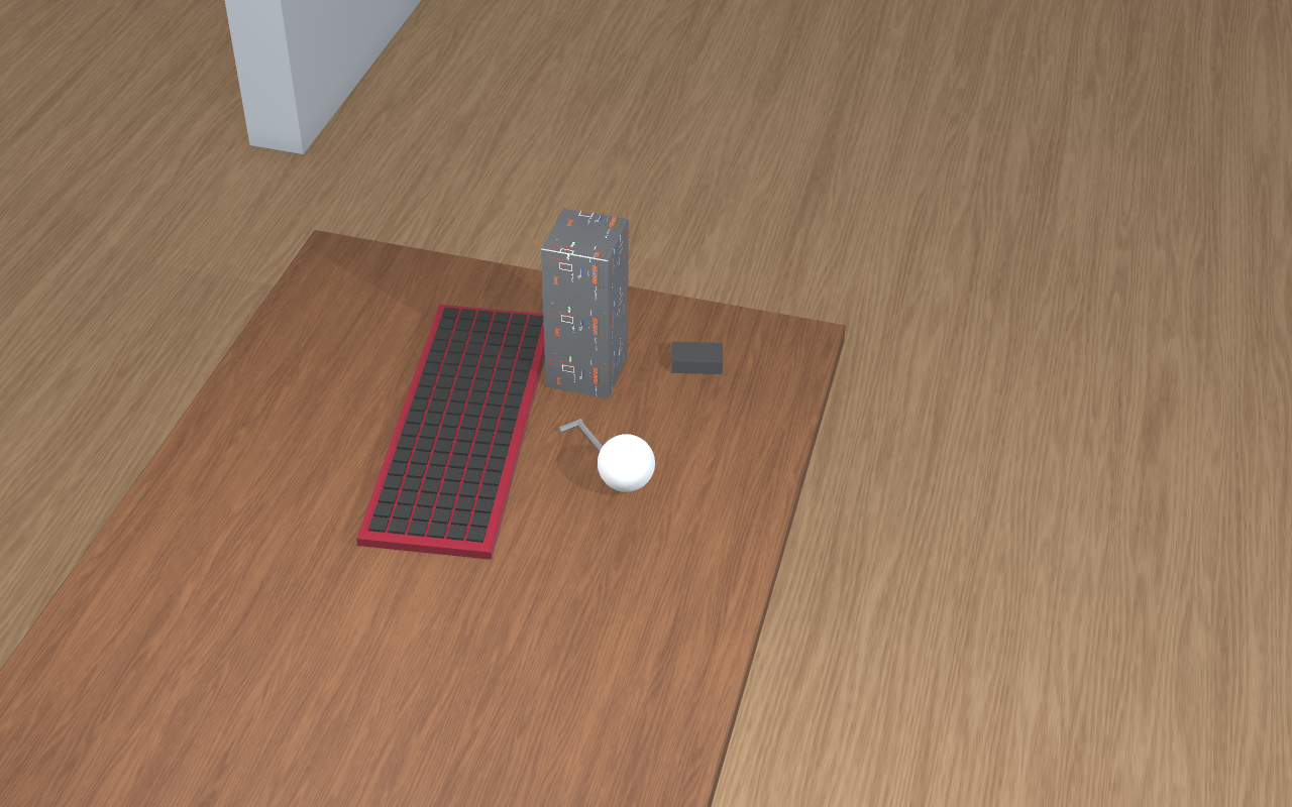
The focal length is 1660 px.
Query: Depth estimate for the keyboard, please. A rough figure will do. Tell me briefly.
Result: The depth is 1.7 m.
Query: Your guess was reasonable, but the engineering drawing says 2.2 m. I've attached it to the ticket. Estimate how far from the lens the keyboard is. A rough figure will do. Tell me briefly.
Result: That's given as 2.2 m.
